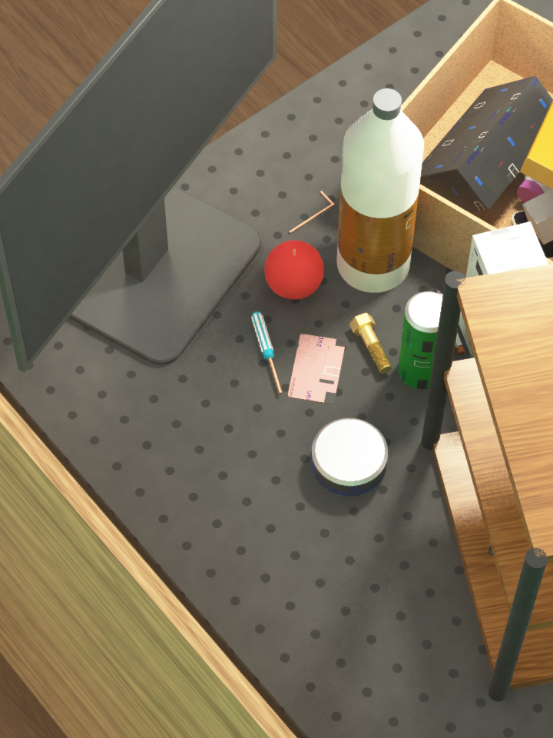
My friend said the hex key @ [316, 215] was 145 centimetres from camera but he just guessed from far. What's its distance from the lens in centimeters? Roughly 233 centimetres
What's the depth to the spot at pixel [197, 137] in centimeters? Roughly 218 centimetres
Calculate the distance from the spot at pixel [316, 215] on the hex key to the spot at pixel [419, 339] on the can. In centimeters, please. Roughly 29 centimetres
